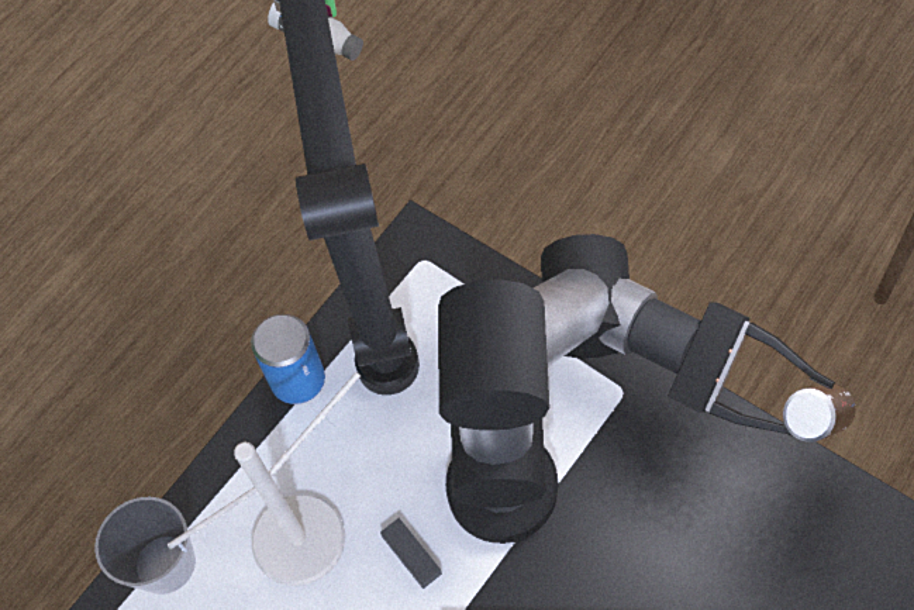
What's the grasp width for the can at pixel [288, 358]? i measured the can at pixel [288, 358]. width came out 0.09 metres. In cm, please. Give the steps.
Actual span = 9.0 cm, as given
There's nothing to calculate: the width is 9.0 cm.
